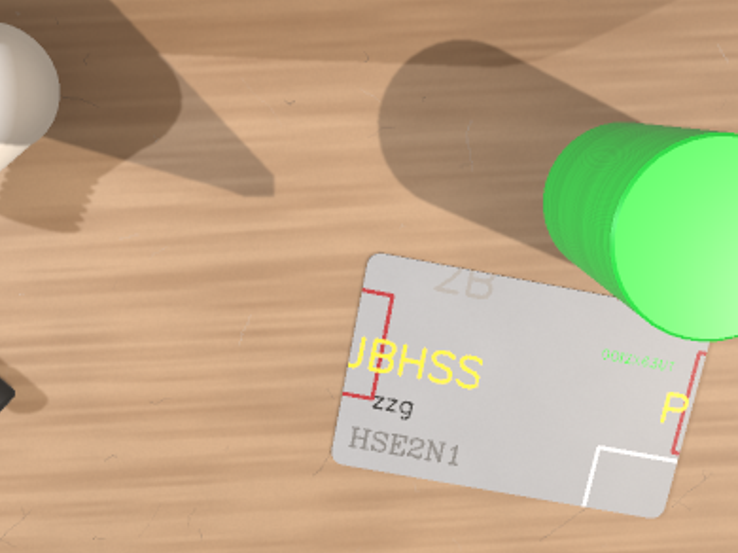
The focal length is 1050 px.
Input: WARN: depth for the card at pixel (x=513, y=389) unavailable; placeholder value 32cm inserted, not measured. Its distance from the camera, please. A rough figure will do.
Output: about 26cm
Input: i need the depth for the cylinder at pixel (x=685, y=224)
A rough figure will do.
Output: about 18cm
